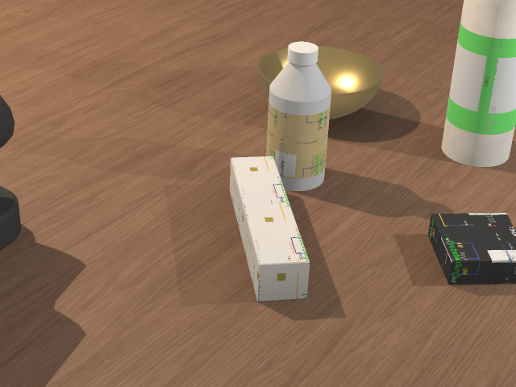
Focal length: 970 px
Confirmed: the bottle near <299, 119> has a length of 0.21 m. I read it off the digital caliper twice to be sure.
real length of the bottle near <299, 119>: 0.21 m
